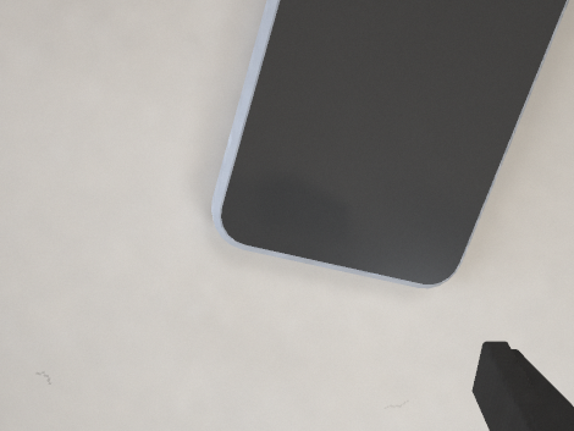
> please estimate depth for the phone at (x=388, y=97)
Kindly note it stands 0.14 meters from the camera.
0.14 meters.
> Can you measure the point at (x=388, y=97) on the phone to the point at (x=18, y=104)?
0.091 meters.
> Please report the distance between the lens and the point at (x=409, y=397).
0.18 meters.
